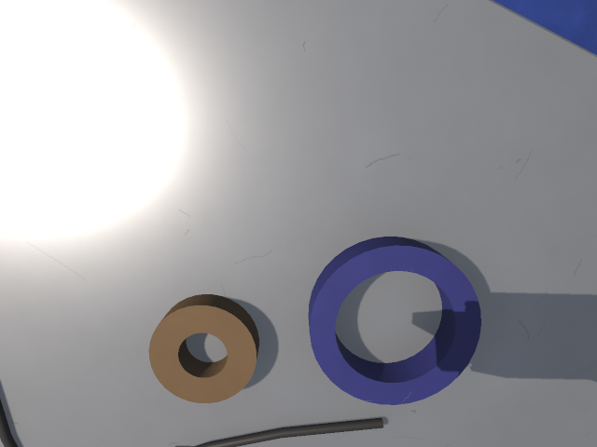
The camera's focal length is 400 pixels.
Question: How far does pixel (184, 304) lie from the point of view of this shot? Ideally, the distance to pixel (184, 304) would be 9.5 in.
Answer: 10.4 in.

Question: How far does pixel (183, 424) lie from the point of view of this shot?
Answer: 11.6 in.

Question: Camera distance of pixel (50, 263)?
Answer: 10.6 in.

